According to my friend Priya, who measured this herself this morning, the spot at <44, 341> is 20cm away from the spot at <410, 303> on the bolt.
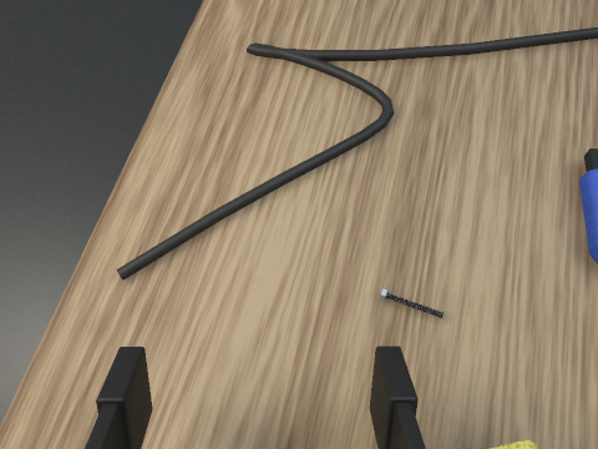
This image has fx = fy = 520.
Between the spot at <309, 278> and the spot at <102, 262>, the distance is 12.1cm.
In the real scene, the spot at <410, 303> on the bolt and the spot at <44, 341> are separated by 20cm, point to point.
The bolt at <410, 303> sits 27.6cm from the camera.
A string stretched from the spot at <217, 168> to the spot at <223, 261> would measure 6.3cm.
